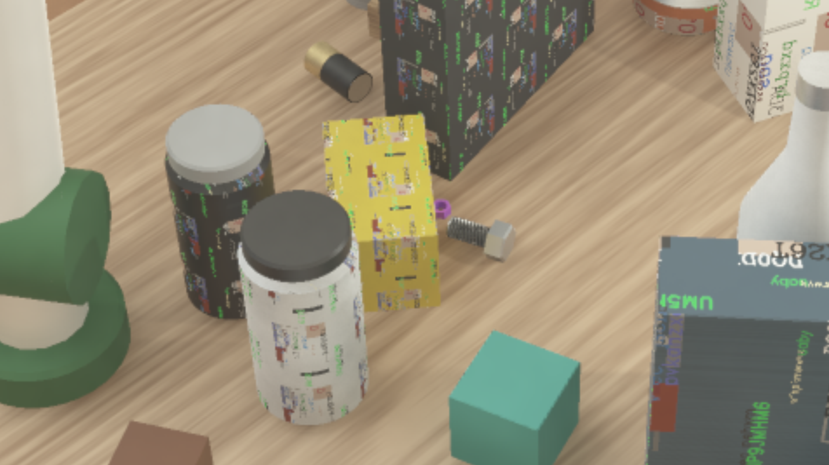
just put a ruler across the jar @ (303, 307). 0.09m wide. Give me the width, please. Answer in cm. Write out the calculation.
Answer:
Real span ≈ 9.0 cm (from the question)
Answer: 9.0 cm
